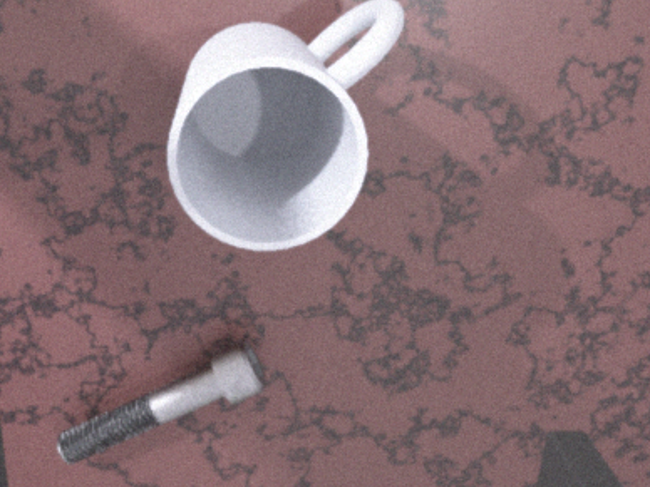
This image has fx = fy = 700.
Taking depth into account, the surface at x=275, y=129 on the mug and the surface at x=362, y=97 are 4.6cm apart.
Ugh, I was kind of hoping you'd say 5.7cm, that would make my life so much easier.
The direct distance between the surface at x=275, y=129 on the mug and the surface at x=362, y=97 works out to 4.6cm.
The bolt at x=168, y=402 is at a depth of 37.9cm.
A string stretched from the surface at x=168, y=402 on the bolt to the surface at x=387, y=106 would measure 19.6cm.
